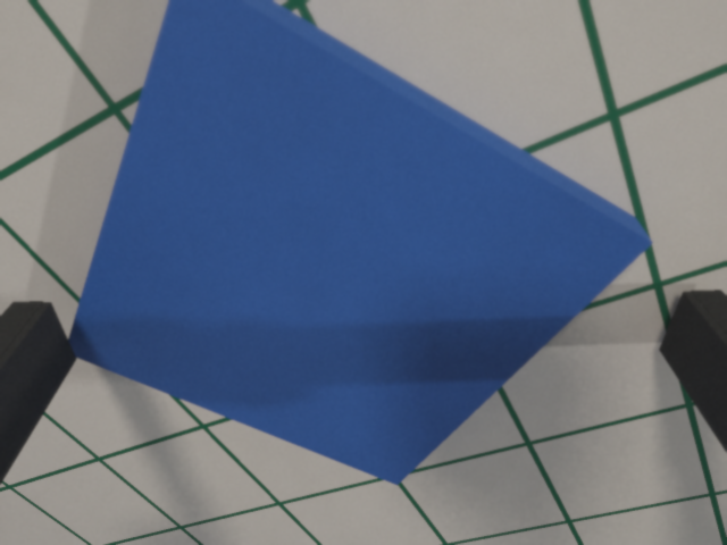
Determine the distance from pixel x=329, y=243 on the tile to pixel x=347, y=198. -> about 8 mm
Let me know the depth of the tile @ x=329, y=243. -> about 80 mm
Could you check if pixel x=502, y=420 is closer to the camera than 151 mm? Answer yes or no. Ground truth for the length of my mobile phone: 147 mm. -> yes
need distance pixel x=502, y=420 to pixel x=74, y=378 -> about 90 mm
